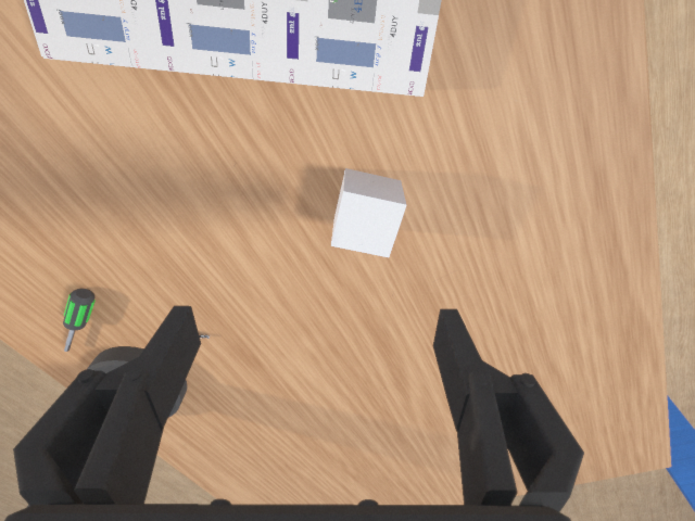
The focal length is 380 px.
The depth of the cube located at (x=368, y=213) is 8.9 inches.
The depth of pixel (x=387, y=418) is 15.7 inches.
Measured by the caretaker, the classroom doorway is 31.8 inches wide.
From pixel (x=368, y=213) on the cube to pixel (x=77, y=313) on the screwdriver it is 9.9 inches.
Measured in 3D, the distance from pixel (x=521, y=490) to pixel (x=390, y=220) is 17.2 inches.
